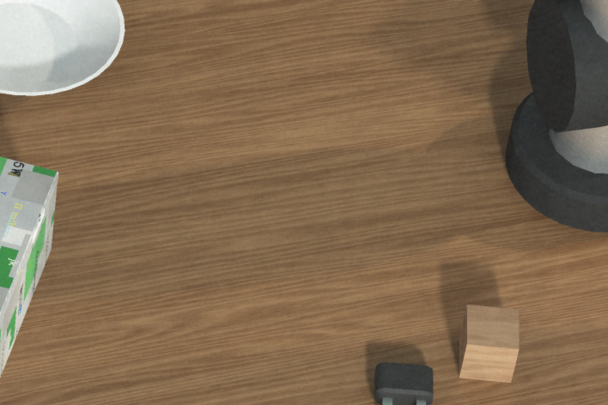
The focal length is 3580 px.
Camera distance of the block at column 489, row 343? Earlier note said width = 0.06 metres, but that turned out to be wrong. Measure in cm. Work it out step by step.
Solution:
True size: about 3.8 cm
Edges: (460, 340), (519, 346)
Size in the image = sqrt((519 - 460)^2 + (346 - 340)^2) = 59 px
Depth = focal length * true size / size in the image = 3580 * 3.8 / 59 = 230.6 cm
